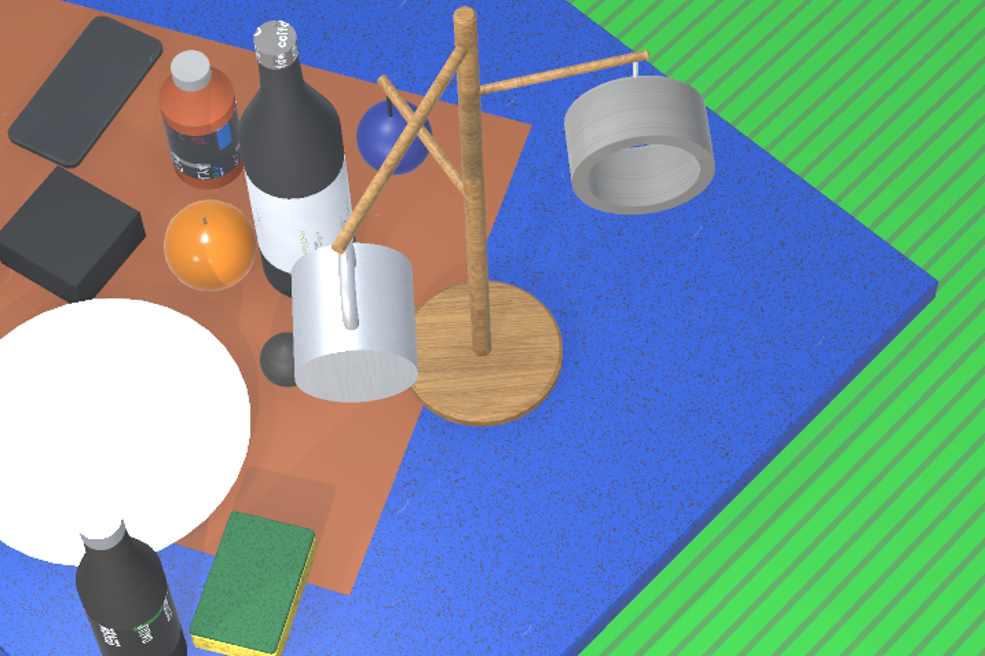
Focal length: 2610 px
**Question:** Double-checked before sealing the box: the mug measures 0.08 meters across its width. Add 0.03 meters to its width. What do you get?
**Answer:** 0.11 meters.

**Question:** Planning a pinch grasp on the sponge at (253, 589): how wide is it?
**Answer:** Roughly 0.07 meters.

